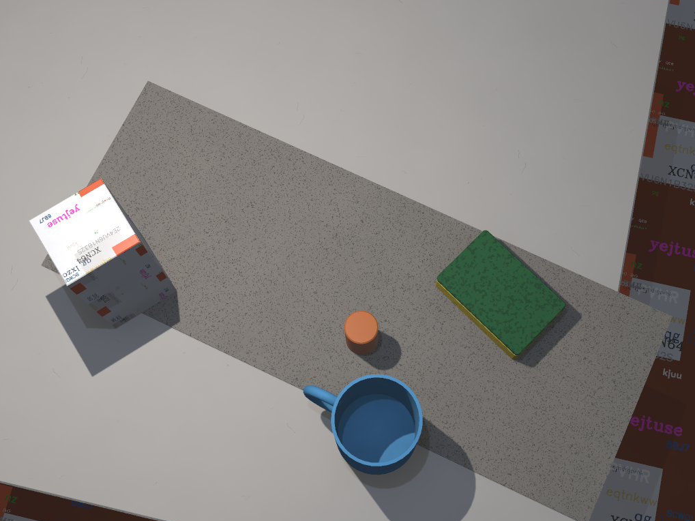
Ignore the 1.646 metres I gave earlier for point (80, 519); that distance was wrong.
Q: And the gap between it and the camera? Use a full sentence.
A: Point (80, 519) has a depth from the camera of 1.811 metres.
